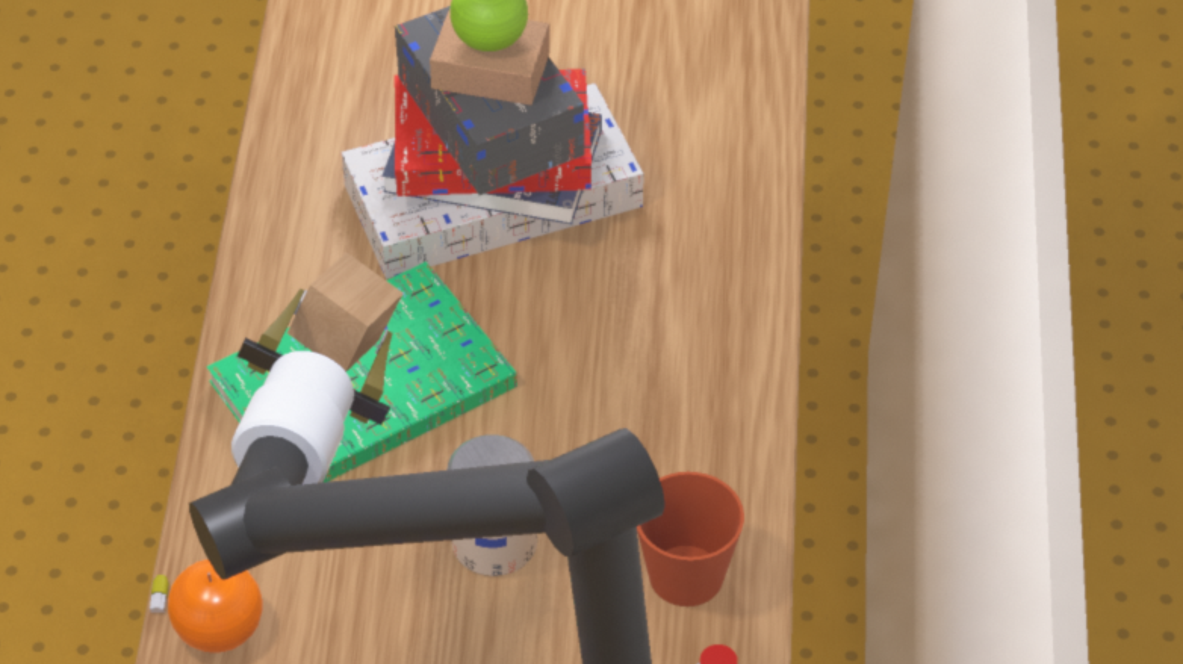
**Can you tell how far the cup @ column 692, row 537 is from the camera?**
234cm

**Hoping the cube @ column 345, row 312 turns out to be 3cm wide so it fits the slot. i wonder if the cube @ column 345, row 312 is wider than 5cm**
yep

